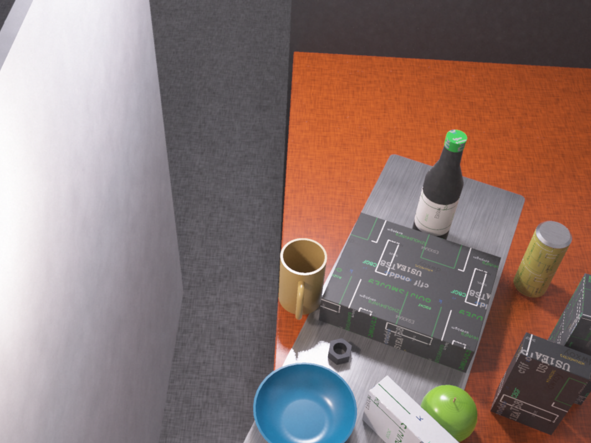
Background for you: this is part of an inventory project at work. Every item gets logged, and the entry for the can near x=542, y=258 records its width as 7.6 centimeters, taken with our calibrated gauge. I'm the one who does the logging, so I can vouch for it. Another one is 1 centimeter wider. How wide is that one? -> 8.6 centimeters
